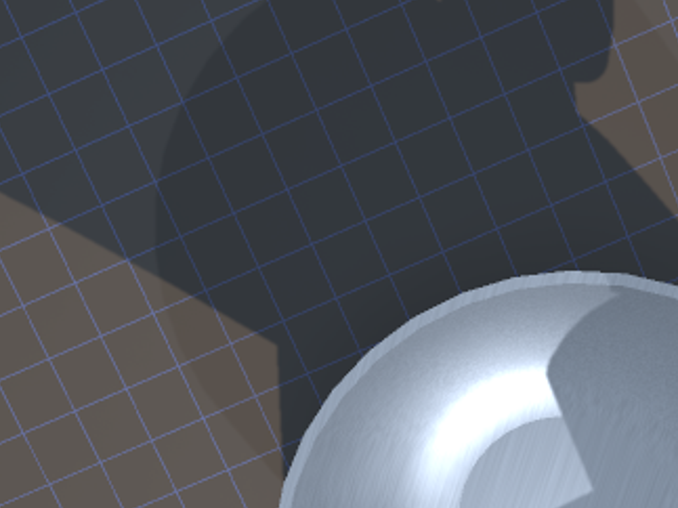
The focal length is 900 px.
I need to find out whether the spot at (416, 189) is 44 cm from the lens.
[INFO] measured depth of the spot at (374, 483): 25.5 cm
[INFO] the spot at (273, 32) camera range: 27.6 cm
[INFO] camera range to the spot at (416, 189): 27 cm
